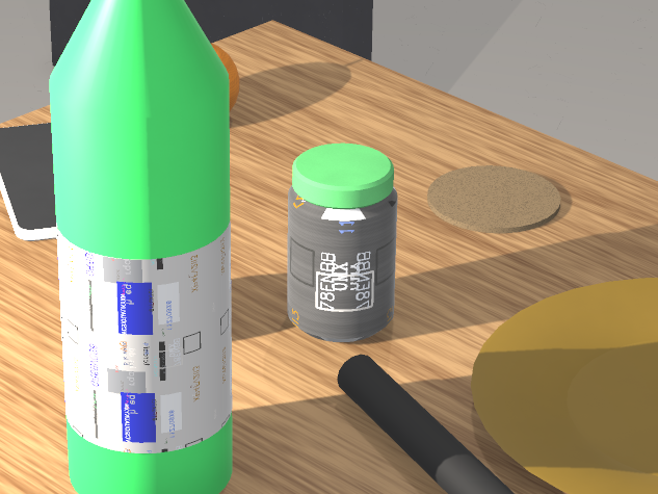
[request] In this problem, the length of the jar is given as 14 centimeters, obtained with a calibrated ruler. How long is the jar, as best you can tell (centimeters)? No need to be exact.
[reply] 14
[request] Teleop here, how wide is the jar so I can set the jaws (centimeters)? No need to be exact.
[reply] 8
